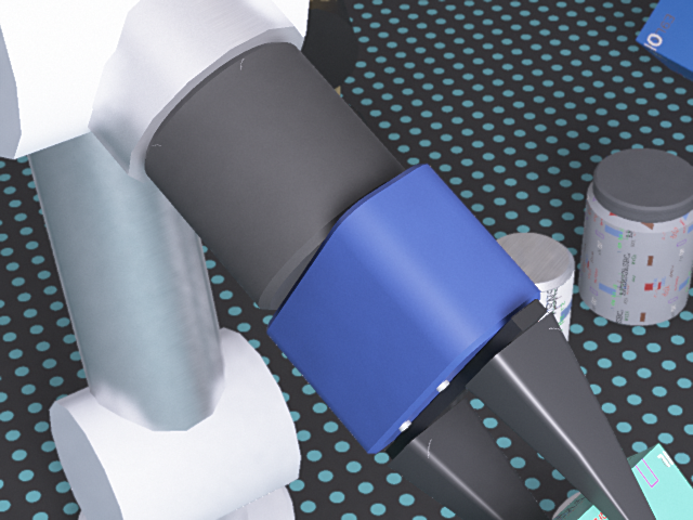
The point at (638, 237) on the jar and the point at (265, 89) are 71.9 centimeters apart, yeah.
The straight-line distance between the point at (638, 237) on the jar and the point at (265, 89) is 71.9 centimeters.
